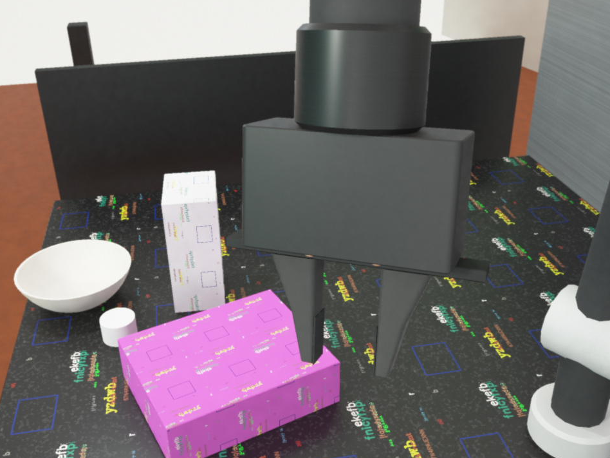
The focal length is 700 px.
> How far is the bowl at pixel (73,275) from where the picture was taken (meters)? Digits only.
0.977
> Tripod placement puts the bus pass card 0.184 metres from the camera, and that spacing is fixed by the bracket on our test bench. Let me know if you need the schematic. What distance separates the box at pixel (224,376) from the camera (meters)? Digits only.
0.716
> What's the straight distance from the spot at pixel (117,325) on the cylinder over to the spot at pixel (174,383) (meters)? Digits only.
0.167
